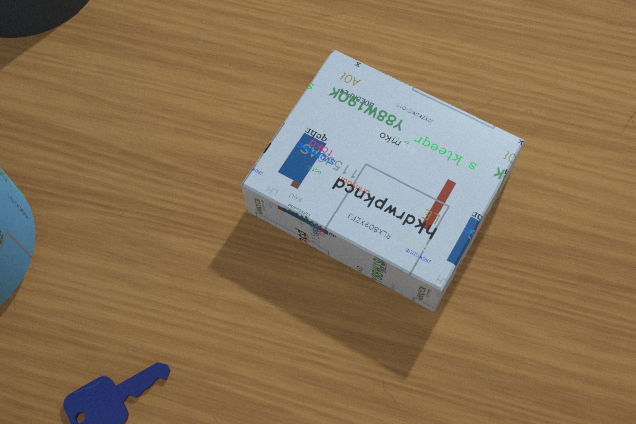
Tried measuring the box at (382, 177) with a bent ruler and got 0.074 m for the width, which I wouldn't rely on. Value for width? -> 0.086 m
